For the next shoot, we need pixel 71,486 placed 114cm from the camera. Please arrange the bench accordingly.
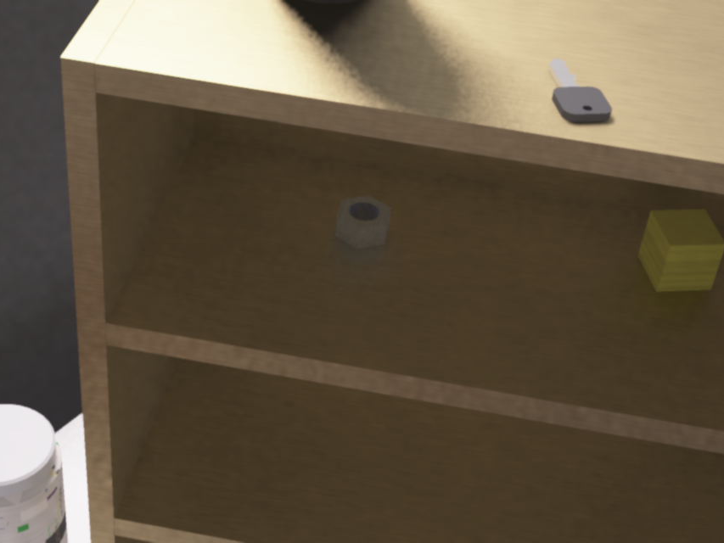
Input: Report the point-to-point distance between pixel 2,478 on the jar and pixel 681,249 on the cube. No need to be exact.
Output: about 49cm
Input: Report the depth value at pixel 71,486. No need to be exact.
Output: about 108cm
